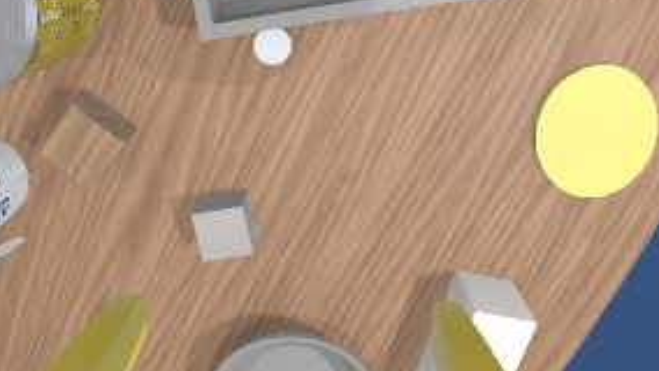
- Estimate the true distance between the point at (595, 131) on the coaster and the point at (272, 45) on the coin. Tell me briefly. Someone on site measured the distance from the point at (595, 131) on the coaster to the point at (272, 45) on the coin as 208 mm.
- According to the information above, 208 mm.
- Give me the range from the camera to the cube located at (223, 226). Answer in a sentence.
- That's 392 mm.
